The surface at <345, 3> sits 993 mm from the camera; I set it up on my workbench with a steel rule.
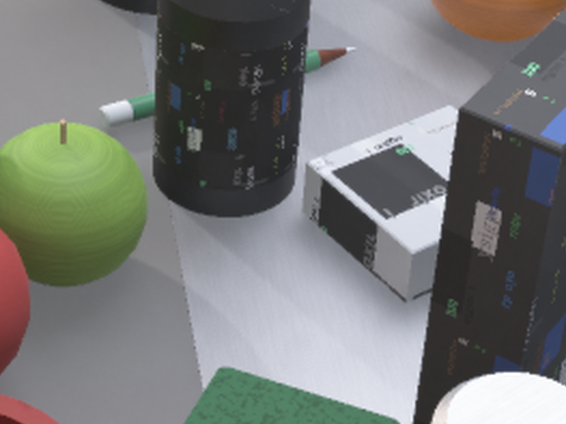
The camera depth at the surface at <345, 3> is 993 mm.
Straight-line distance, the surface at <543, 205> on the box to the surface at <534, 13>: 307 mm.
